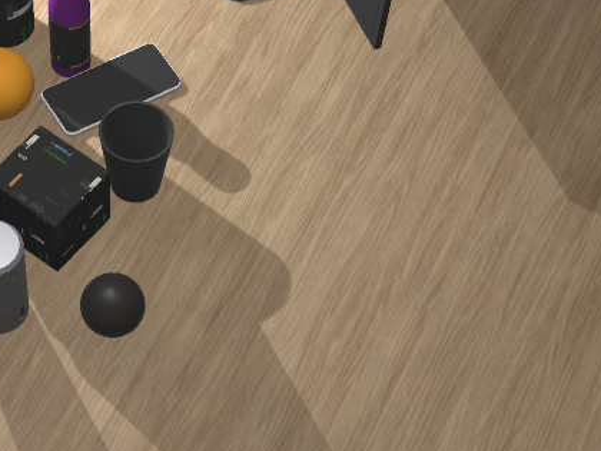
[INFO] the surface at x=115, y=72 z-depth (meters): 1.8
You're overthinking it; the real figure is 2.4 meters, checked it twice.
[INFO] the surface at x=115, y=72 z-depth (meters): 2.4
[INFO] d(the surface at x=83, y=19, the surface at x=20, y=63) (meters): 0.1
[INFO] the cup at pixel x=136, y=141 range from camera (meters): 2.3
